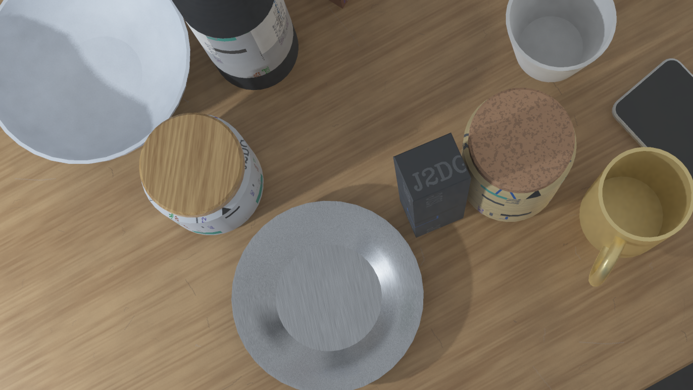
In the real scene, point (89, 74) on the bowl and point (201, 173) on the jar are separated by 19 cm, point to point.
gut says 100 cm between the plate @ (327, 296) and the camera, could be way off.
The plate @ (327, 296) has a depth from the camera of 96 cm.
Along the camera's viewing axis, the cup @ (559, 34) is 98 cm out.
